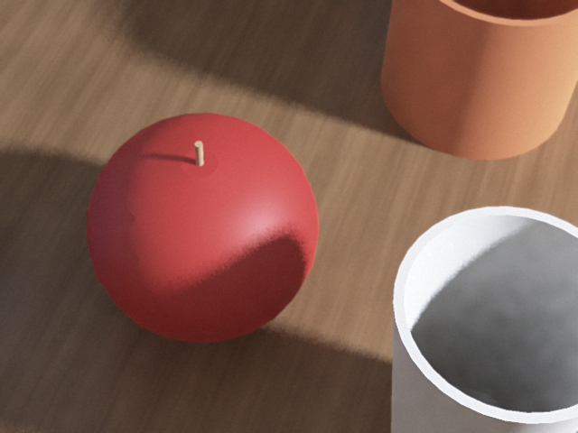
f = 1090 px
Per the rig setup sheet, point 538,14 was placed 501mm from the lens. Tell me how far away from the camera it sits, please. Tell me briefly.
Depth: 501mm.
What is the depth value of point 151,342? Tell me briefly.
421mm from the camera.
